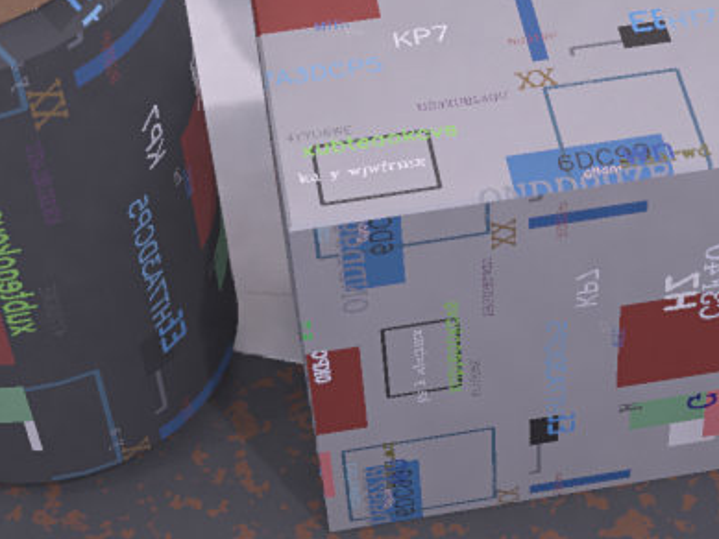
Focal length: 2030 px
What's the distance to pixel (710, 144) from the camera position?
0.368 m, roughly.
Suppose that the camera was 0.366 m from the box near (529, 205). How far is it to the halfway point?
Going by the figure you gave, it's 0.183 m.
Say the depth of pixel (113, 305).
That's 0.41 m.
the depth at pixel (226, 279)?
It's 0.451 m away.
